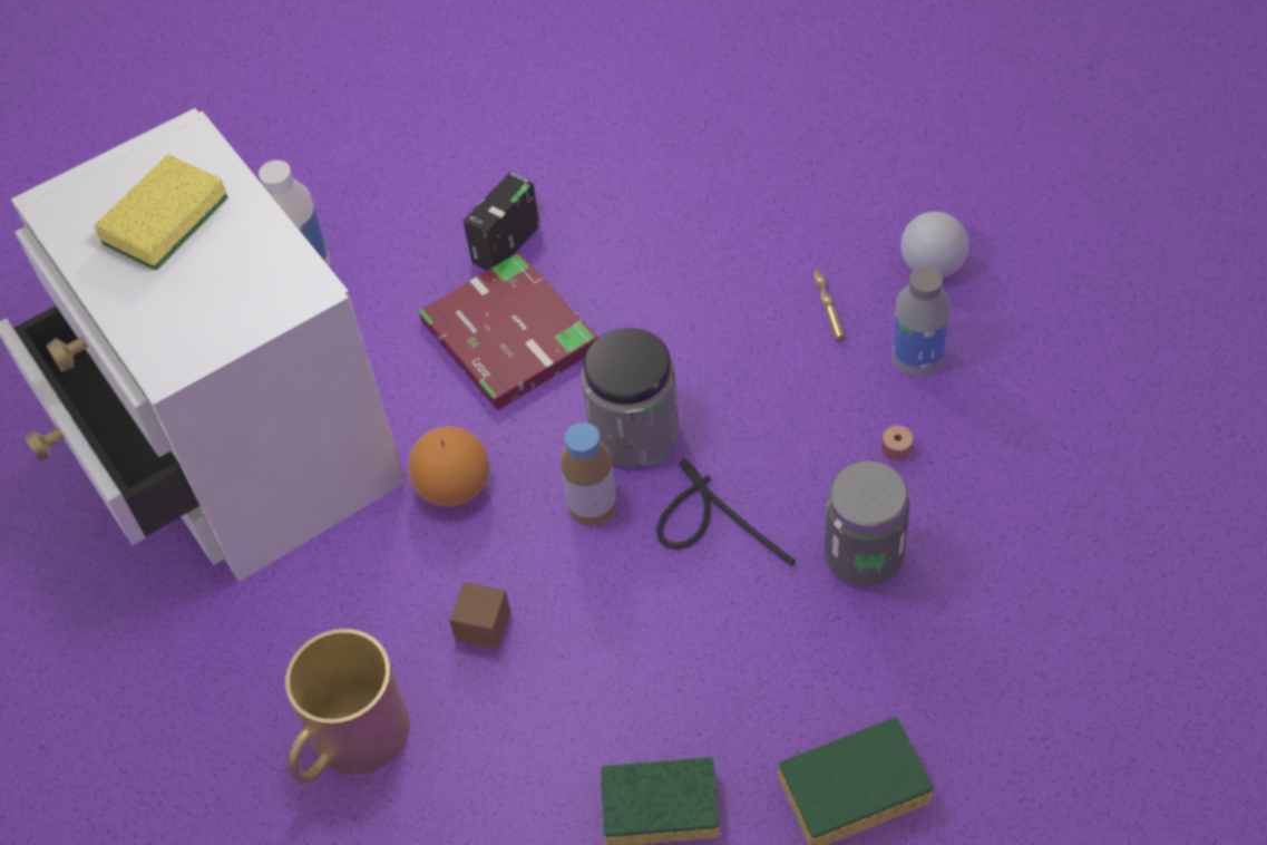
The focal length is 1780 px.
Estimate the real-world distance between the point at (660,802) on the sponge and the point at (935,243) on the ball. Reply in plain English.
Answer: ~0.62m
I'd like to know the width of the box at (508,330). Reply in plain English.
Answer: 0.12m or so.
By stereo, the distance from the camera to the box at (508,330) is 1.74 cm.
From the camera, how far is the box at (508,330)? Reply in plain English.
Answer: I think there's been a mix-up: it looks like 1.74m, not 1.74 cm.
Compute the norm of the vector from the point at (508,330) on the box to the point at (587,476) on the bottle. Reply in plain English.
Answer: Just about 0.24m.
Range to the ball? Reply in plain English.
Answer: 1.74m or so.
